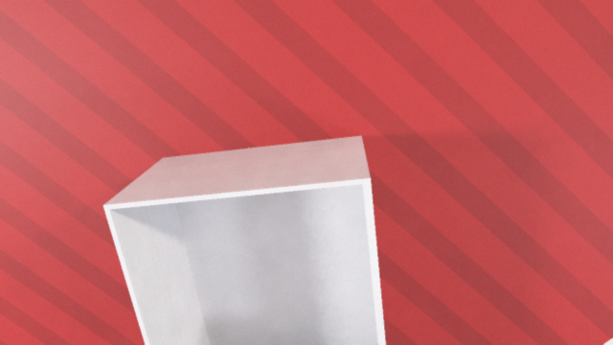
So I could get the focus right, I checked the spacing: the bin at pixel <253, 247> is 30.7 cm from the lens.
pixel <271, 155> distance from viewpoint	26.3 cm
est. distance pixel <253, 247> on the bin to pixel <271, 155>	7.8 cm
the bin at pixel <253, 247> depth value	30.7 cm
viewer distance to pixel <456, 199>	29 cm
